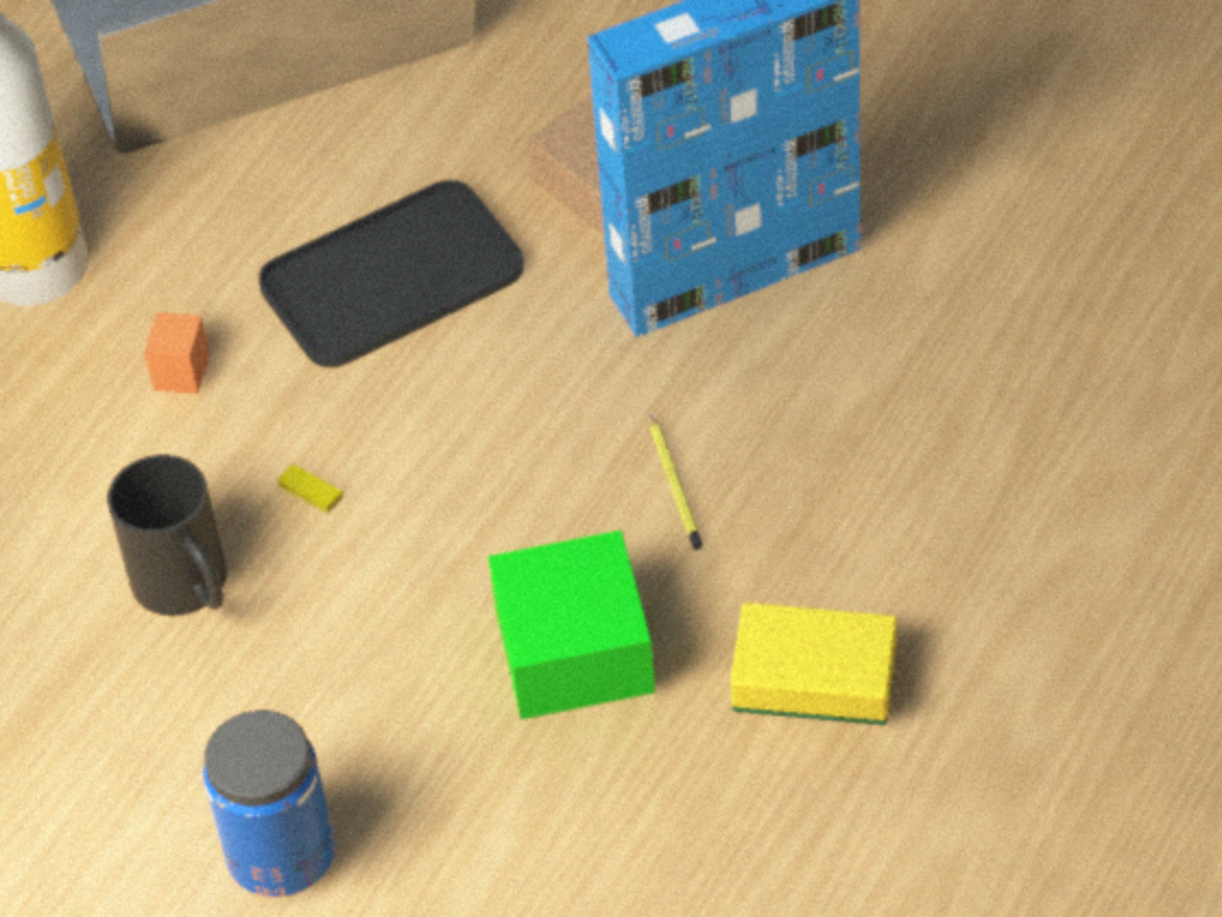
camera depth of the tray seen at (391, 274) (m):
2.84
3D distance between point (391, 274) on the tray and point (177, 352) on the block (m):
0.2
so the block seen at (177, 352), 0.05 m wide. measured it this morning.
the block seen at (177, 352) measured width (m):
0.05
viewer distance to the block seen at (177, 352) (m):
2.62
